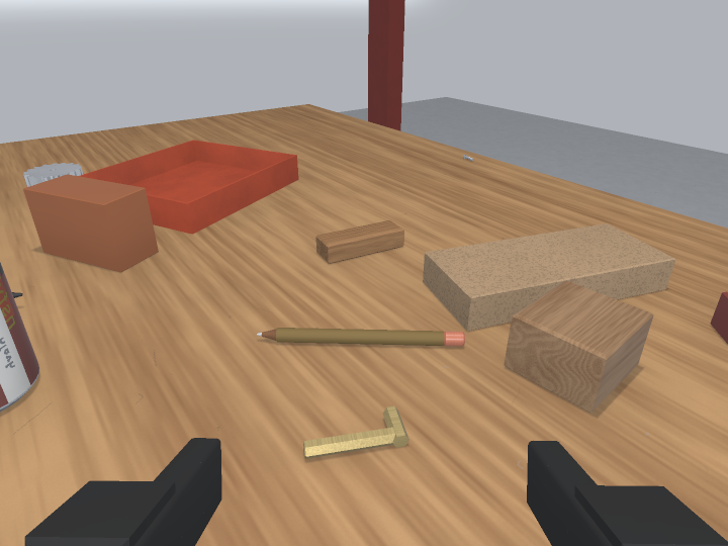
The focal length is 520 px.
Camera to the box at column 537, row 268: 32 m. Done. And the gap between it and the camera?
About 32 centimetres, going by the photo. Is 32 m a typo?
